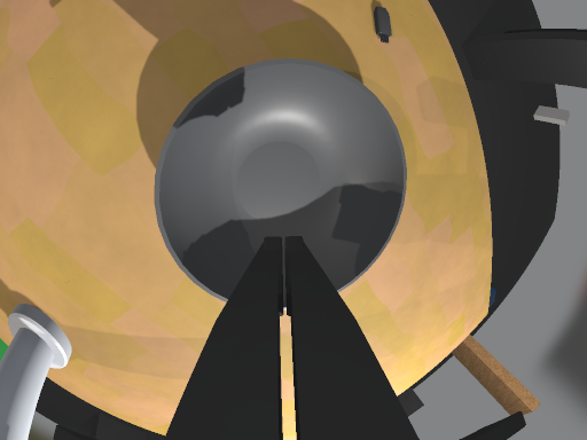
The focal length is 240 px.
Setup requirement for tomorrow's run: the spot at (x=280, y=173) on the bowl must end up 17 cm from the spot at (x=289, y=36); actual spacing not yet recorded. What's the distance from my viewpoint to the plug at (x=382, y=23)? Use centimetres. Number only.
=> 14.4
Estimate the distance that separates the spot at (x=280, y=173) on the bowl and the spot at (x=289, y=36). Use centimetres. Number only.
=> 10.4
